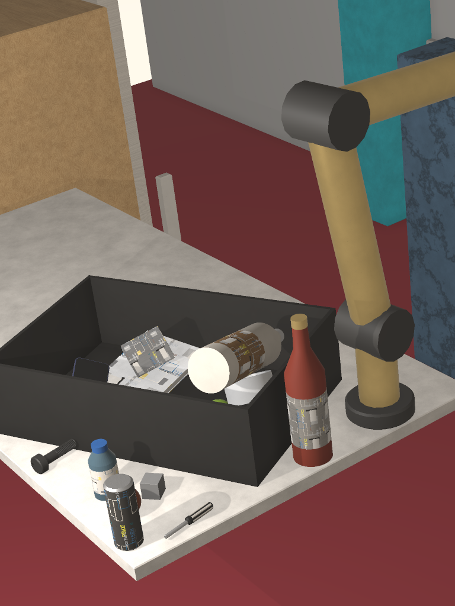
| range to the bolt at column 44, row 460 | 2.58 meters |
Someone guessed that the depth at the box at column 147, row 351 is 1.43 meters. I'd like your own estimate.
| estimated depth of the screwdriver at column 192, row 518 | 2.39 meters |
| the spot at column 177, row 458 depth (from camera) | 2.53 meters |
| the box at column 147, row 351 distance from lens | 2.76 meters |
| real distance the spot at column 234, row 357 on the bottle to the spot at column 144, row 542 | 0.38 meters |
